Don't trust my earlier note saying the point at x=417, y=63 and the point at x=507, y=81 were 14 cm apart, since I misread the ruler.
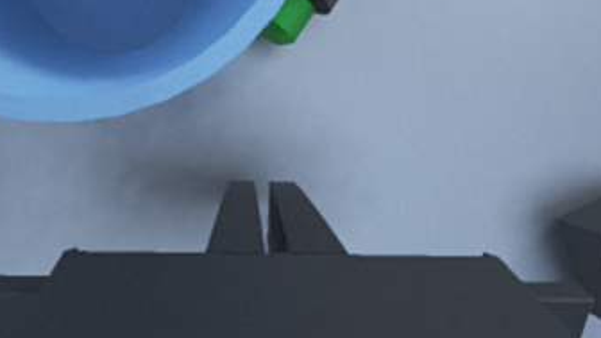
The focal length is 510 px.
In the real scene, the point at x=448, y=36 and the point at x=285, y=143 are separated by 6 cm, point to point.
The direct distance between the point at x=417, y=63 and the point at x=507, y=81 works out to 3 cm.
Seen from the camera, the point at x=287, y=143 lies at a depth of 15 cm.
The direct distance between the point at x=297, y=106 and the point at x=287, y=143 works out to 1 cm.
